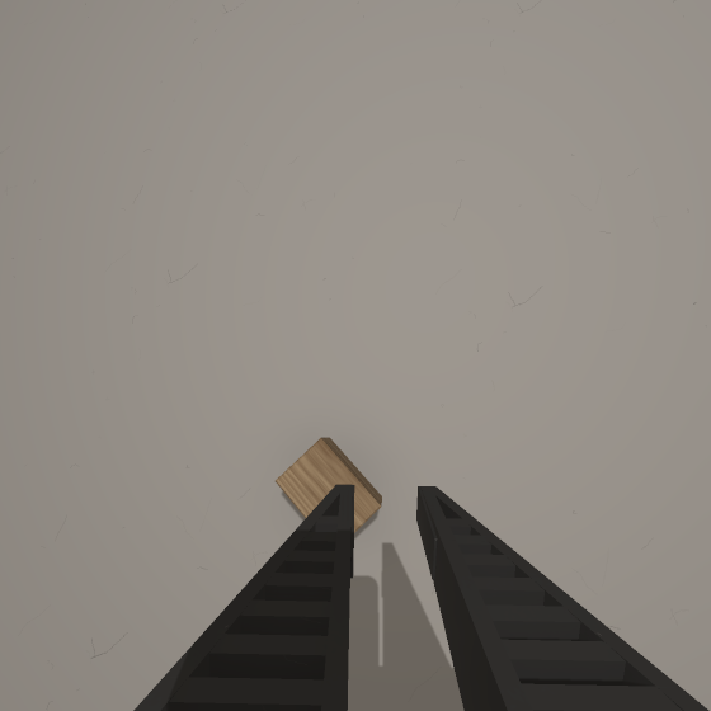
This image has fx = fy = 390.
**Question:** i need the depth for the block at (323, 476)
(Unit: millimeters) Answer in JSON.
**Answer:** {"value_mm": 214}

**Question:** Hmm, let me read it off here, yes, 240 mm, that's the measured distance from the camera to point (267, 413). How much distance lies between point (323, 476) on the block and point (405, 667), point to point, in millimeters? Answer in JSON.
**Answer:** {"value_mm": 113}

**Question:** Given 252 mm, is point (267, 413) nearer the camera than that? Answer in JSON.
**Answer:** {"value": true}

